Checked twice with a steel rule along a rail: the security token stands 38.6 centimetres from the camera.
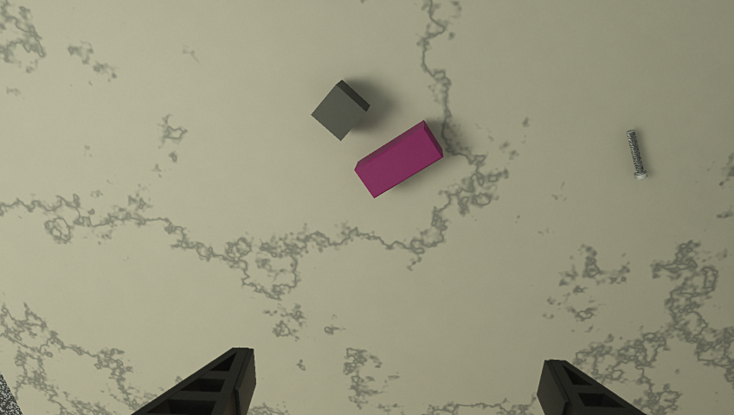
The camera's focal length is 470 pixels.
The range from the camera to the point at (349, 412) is 42.6 centimetres.
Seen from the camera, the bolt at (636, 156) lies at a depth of 31.1 centimetres.
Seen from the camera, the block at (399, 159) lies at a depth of 31.1 centimetres.
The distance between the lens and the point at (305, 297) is 38.5 centimetres.
